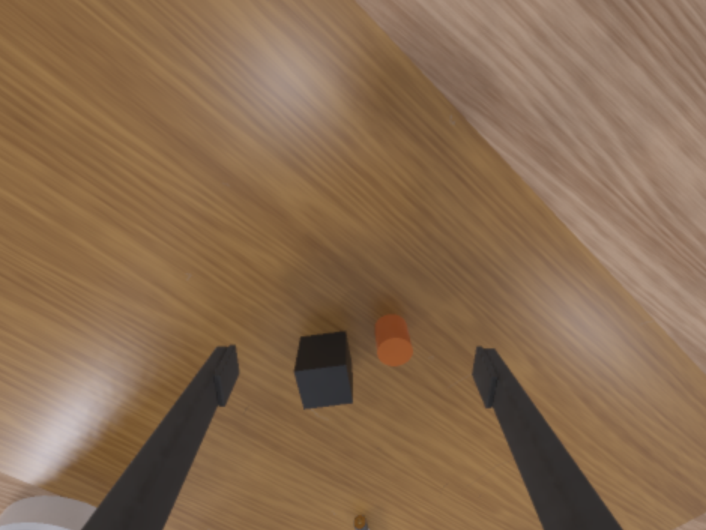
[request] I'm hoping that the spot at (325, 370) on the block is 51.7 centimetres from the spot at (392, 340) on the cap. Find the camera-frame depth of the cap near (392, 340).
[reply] roughly 19.1 centimetres
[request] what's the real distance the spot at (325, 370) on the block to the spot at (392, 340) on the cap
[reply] roughly 4 centimetres
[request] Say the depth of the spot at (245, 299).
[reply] roughly 20.3 centimetres
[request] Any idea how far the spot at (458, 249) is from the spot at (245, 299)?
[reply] roughly 12.6 centimetres
